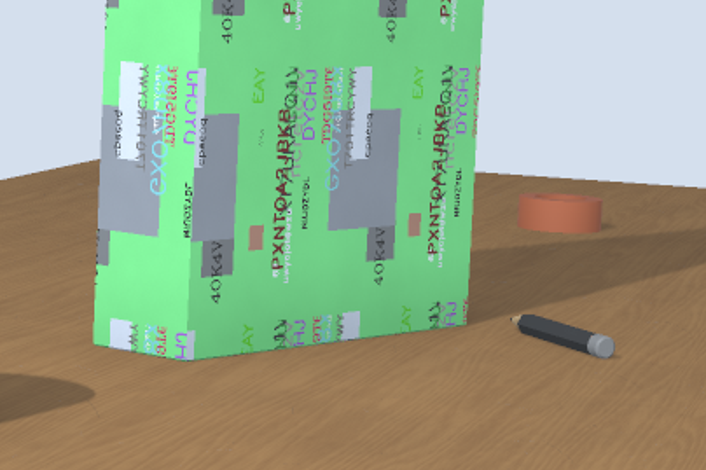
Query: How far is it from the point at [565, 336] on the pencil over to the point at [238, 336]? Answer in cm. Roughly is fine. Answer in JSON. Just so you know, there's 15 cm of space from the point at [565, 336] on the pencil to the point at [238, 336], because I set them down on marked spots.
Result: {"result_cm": 15}
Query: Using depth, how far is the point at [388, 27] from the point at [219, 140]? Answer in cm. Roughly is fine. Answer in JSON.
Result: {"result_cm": 11}
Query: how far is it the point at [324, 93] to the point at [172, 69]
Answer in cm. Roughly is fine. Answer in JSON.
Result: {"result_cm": 8}
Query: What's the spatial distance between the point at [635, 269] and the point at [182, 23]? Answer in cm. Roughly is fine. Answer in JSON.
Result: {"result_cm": 46}
